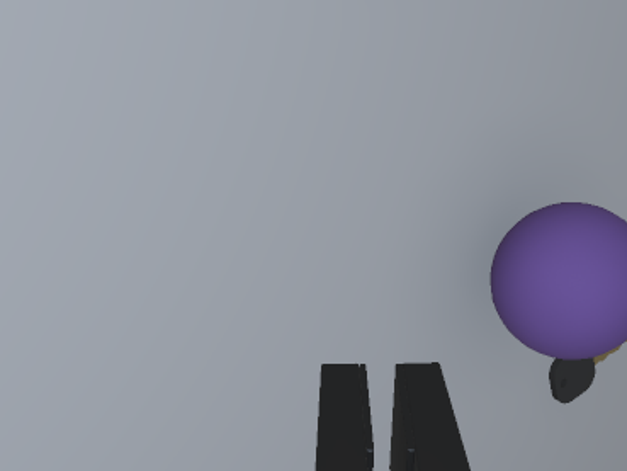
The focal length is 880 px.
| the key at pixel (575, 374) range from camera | 372mm |
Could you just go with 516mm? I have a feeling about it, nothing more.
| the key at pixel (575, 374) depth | 372mm |
